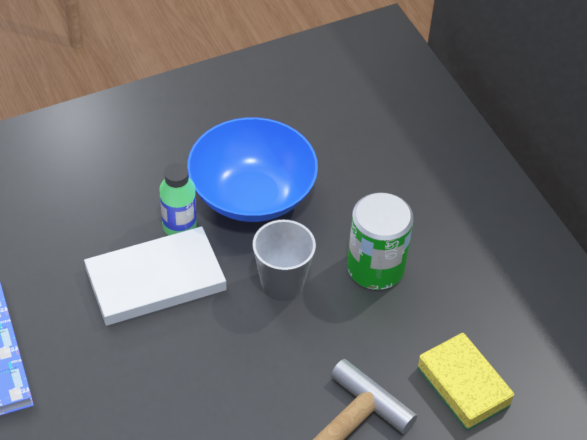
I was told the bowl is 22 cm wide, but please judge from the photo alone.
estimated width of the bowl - 17 cm.
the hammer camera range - 145 cm.
